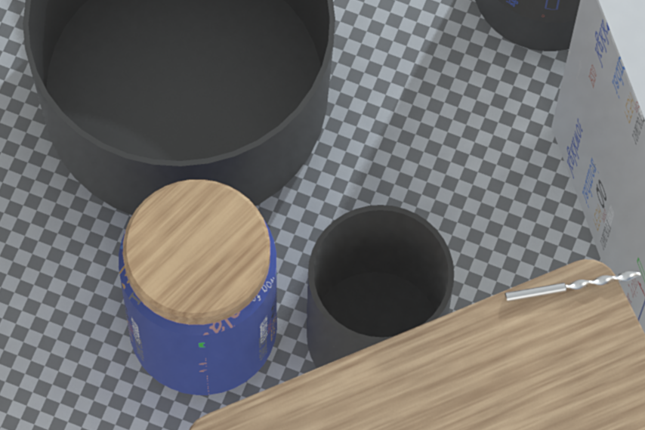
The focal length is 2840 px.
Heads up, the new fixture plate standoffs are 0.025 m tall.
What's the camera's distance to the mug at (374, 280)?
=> Roughly 1.59 m
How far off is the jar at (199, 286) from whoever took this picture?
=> Roughly 1.45 m
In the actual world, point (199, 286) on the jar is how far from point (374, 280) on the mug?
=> Roughly 0.16 m
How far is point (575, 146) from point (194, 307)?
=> Roughly 0.26 m
